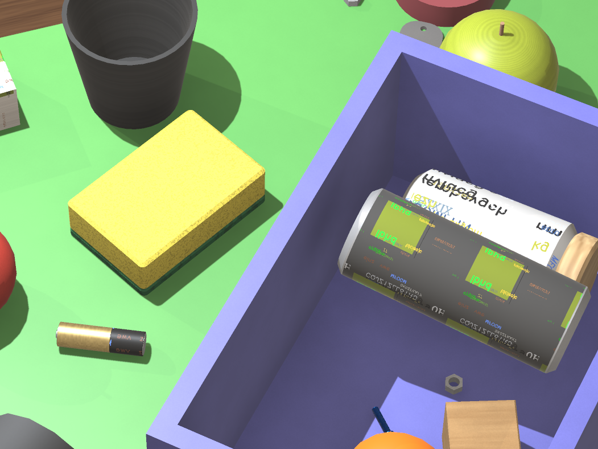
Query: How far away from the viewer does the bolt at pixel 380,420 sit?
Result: The camera is 5 feet from the bolt at pixel 380,420.
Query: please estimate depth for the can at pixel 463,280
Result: Depth: 4.8 feet.
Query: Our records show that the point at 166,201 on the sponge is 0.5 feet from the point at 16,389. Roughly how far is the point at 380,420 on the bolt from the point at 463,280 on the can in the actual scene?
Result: I get 0.4 feet.
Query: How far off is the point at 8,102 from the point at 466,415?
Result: I get 1.2 feet.
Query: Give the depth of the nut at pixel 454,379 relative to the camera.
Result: That's 5.5 feet.
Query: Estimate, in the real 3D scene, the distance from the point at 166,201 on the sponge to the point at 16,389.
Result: 0.5 feet
